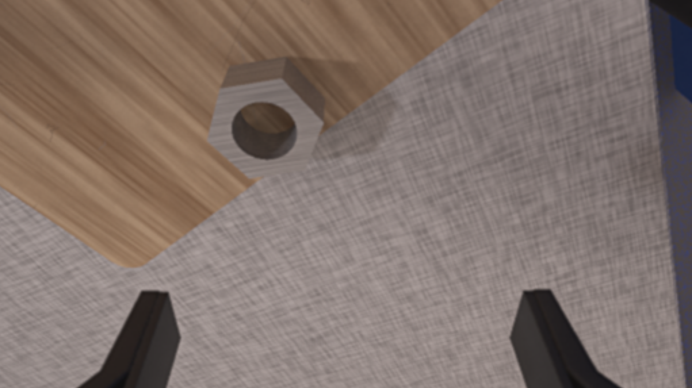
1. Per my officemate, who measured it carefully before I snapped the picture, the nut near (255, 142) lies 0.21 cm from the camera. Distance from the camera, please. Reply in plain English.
Roughly 0.21 m. The 0.21 cm figure must have the wrong number or unit.
